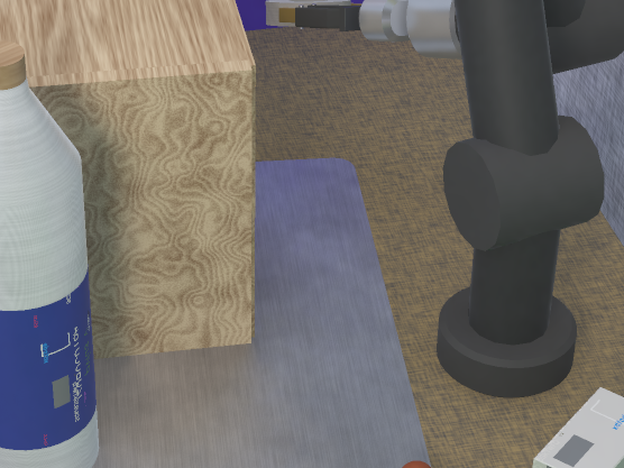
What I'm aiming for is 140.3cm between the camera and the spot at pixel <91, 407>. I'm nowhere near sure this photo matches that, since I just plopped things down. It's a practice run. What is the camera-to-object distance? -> about 121.3cm
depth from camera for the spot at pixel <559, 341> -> about 130.4cm
